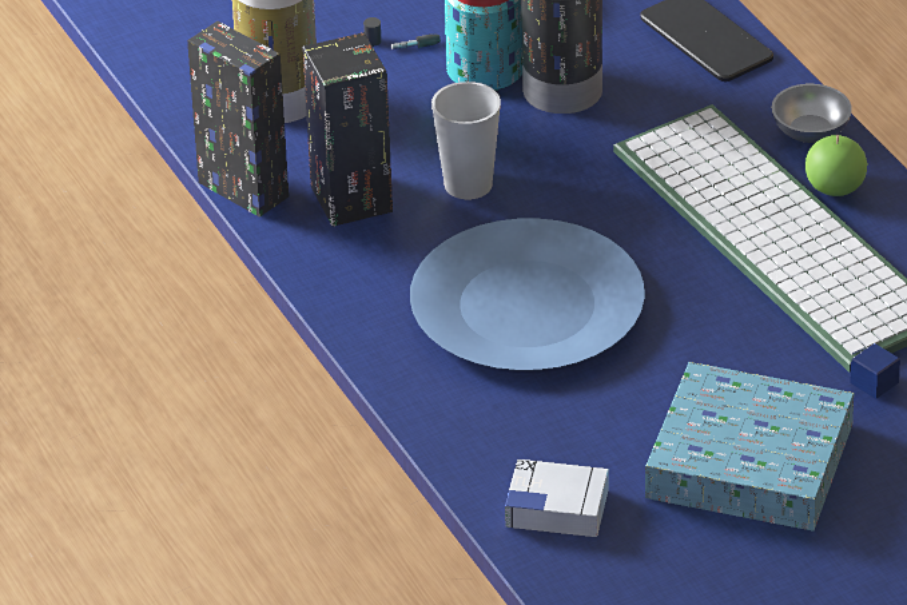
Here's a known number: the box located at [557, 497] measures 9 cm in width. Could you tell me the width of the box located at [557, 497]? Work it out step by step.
Physical size = 9.0 cm, as given
There's nothing to calculate: the width is 9.0 cm.
